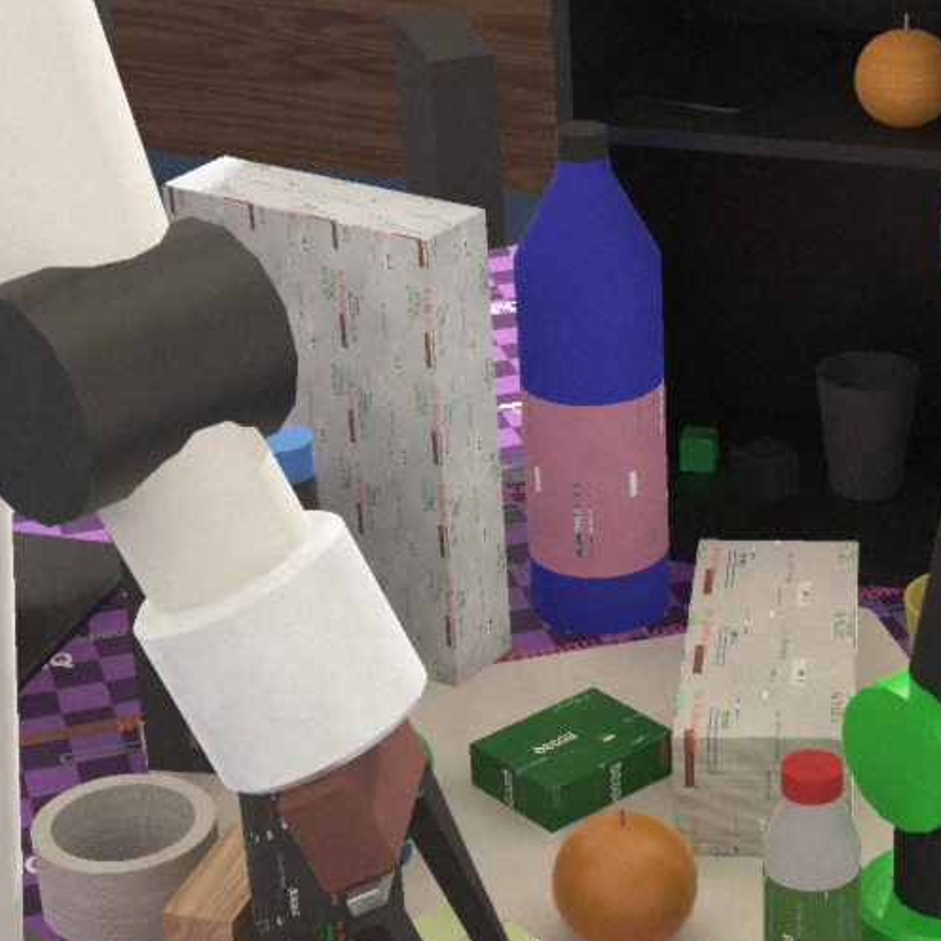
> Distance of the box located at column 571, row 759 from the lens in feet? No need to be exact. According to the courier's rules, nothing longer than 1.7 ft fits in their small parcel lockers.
5 ft
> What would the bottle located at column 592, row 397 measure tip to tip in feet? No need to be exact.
1 ft
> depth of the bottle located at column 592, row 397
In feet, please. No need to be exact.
5 ft
